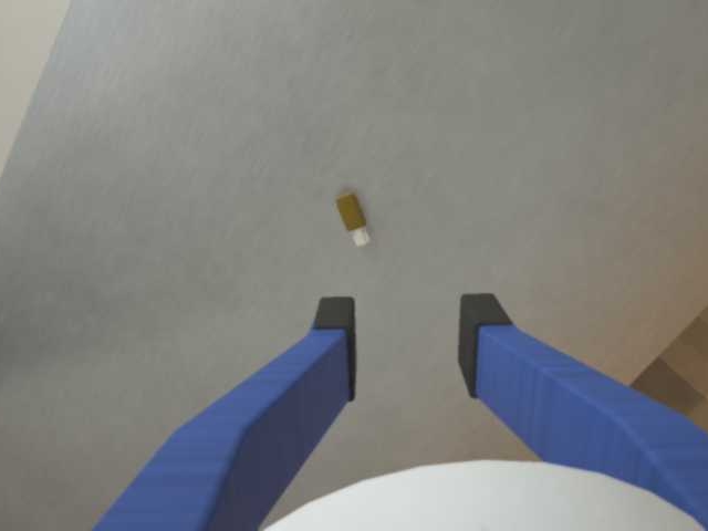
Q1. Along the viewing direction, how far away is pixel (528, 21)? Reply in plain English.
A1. That's 13.4 in.

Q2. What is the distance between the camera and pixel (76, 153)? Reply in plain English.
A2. The camera is 15 in from pixel (76, 153).

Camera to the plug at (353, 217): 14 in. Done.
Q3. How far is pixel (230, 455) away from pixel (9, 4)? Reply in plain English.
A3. I get 42.6 in.

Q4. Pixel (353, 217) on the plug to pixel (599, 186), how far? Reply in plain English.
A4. It comes to 7.6 in.

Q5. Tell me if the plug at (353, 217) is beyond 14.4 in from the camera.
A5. no

